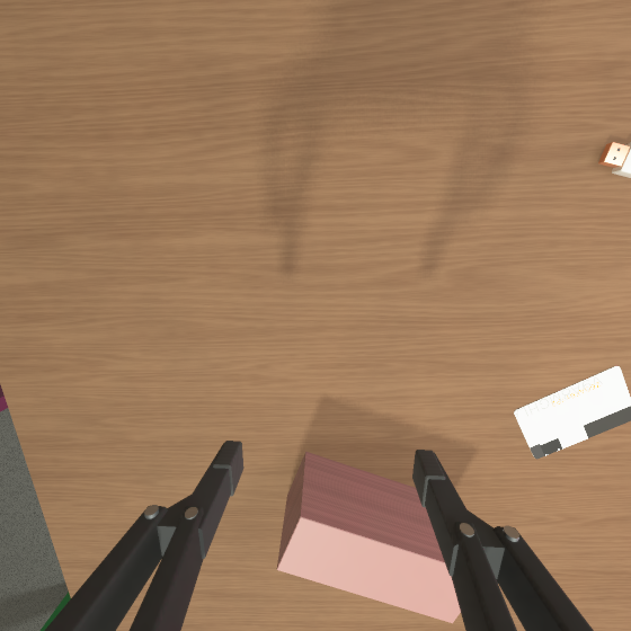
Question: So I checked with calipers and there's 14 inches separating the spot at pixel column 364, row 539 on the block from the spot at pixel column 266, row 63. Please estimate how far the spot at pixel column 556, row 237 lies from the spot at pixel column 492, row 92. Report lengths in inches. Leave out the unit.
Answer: 4.6

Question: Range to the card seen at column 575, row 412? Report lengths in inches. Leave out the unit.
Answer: 10.3

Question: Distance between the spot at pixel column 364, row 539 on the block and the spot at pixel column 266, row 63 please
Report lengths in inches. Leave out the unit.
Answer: 14

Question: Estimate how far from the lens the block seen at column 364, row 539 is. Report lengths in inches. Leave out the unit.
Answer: 8.5

